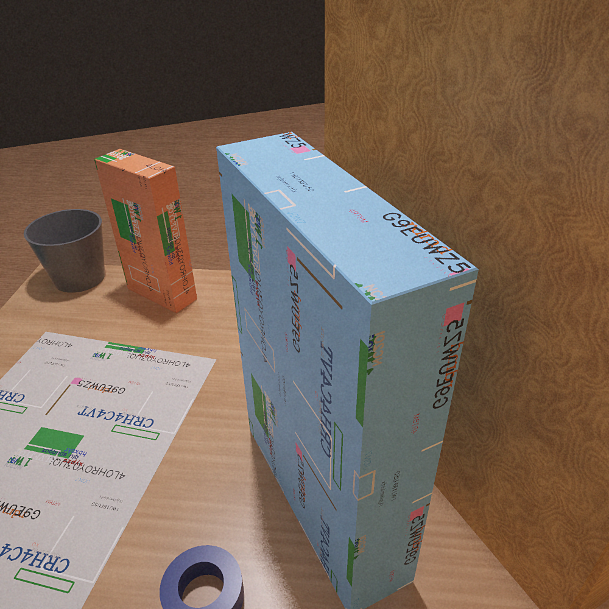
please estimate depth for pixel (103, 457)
497 mm
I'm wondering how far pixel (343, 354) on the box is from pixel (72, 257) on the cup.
504 mm
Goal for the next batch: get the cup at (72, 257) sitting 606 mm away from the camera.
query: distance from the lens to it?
661 mm
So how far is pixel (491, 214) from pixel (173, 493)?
338 mm
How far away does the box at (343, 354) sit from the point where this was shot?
259 mm
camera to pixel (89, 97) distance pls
2869 mm
